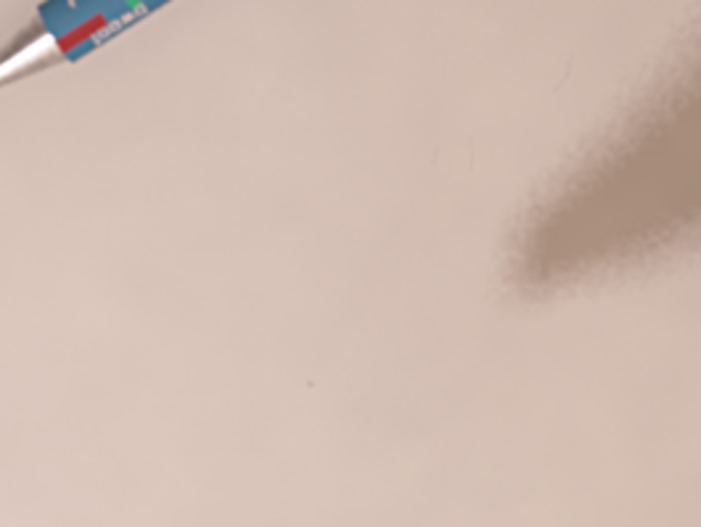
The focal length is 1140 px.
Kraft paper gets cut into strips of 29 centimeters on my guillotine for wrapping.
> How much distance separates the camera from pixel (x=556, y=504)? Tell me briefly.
About 26.5 centimeters.
